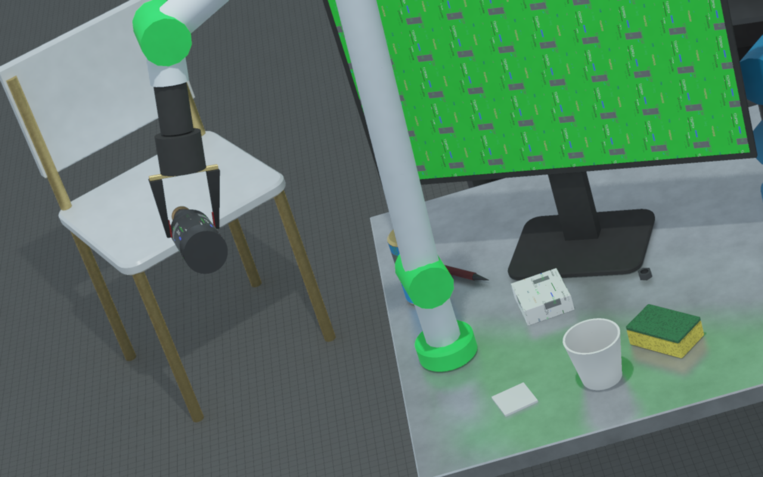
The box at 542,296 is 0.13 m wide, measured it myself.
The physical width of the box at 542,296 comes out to 0.13 m.
